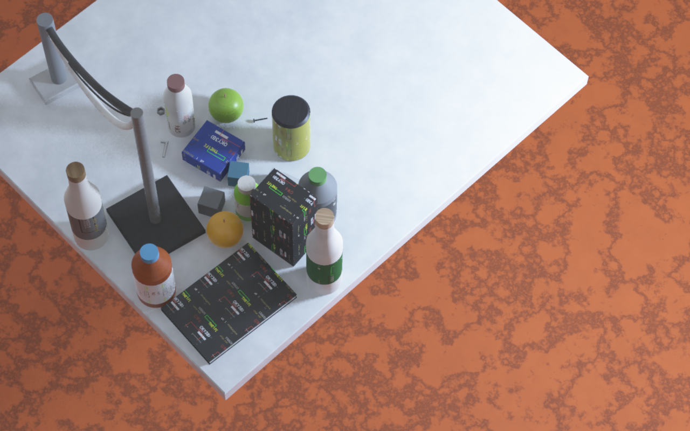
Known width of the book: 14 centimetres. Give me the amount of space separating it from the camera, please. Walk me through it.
True span = 14.0 cm (from the question)
Opposite edges: (206, 273), (251, 332)
Apparent span = √((251 − 206)² + (332 − 273)²) = 74 px
Focal length ≈ 1800 px
Distance from the camera = focal length × true span / apparent span = 1800 × 14.0 / 74 = 340.5 cm
